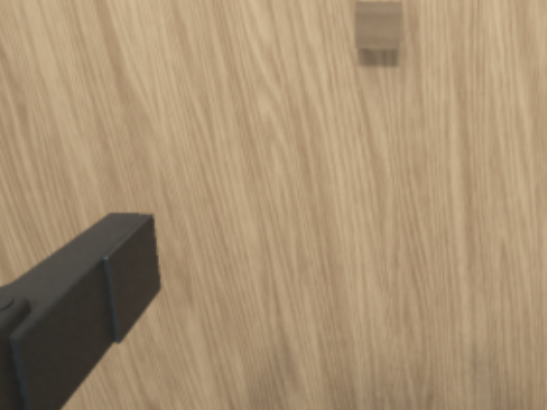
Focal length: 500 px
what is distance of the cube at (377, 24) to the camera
Around 35.2 cm.

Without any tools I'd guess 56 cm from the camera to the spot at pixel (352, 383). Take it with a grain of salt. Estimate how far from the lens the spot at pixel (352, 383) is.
Somewhere near 53.2 cm.

